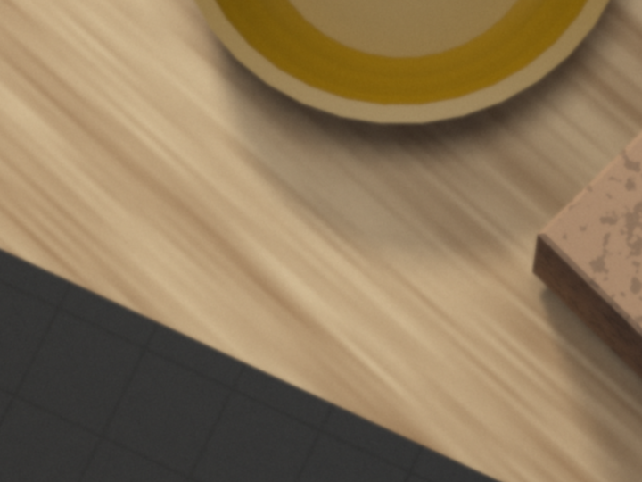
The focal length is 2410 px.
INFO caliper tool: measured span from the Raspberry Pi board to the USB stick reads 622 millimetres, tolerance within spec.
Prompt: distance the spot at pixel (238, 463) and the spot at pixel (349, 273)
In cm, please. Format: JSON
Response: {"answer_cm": 3.7}

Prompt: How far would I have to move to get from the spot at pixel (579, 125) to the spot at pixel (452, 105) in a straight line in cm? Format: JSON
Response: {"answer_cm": 2.7}

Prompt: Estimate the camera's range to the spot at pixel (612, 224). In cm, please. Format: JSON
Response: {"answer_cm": 36.9}

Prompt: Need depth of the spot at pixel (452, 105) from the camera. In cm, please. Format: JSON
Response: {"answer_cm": 39.1}

